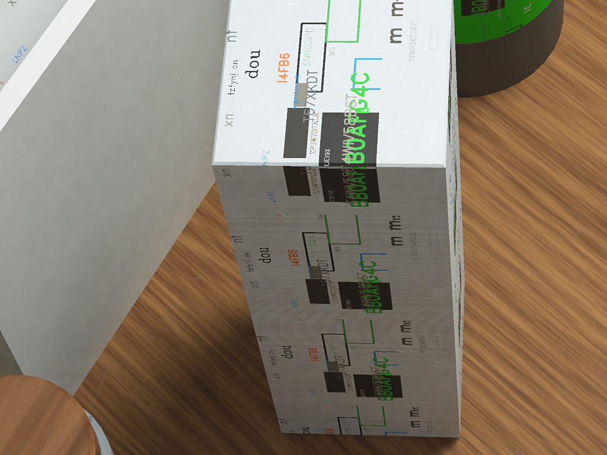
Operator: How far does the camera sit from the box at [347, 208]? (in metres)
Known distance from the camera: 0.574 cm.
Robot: About 0.574 m, going by the photo. Is 0.574 cm a typo?
